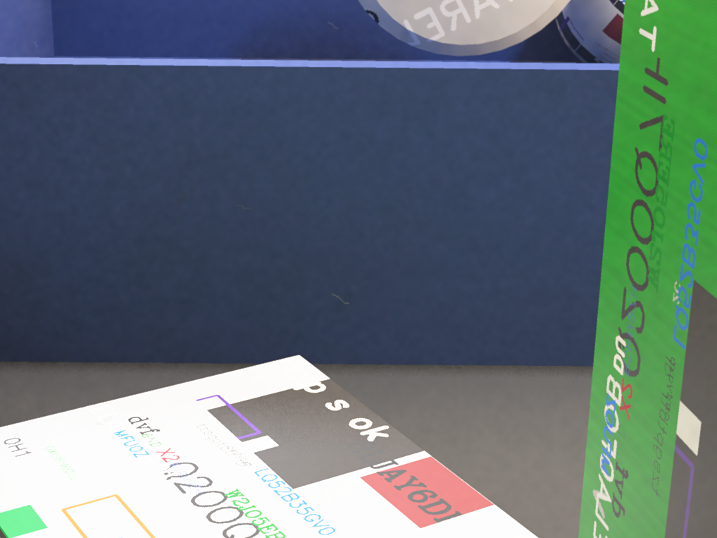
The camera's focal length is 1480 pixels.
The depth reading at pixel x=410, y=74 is 339 mm.
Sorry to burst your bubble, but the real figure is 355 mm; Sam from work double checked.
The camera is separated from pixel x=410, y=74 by 355 mm.
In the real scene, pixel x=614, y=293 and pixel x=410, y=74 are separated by 160 mm, point to point.
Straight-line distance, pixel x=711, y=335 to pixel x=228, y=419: 134 mm.
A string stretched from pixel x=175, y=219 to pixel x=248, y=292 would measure 26 mm.
